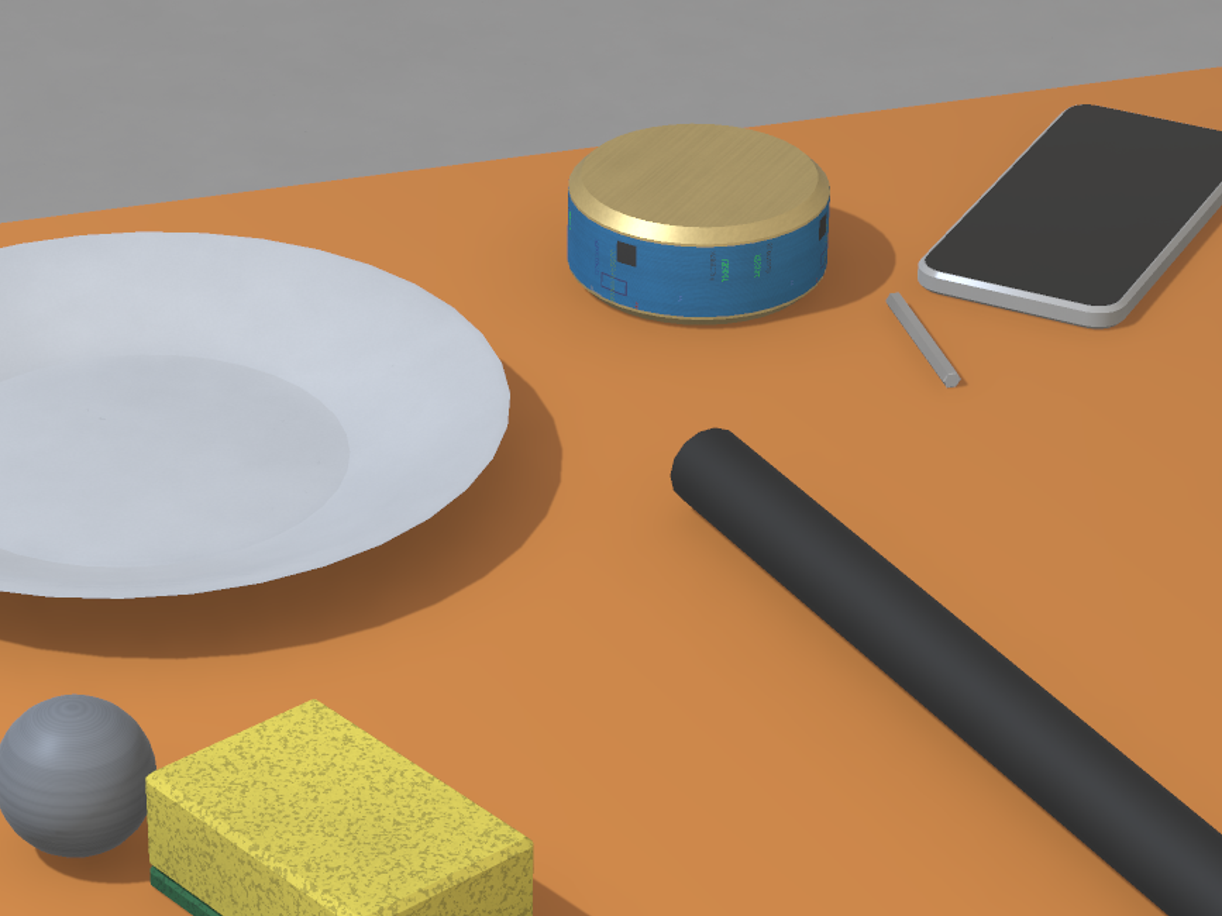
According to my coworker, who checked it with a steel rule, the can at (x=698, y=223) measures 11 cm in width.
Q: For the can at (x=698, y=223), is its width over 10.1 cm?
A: yes
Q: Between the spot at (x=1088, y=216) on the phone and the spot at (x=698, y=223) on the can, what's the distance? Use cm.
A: 19.4
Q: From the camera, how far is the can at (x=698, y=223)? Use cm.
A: 183.9
